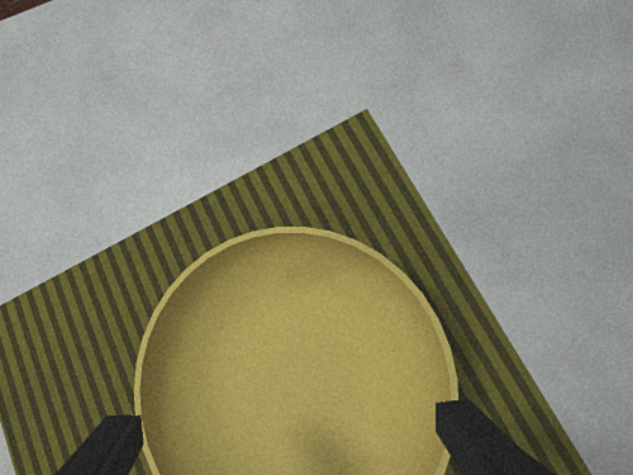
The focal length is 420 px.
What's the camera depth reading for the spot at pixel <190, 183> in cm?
I'd estimate 25.1 cm.
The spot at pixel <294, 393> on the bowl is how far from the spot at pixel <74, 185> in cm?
Straight line: 18.8 cm.
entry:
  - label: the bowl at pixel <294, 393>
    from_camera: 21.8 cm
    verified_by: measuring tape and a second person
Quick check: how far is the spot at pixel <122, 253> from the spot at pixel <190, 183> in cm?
I get 6 cm.
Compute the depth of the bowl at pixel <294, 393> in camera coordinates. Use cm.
That's 21.8 cm.
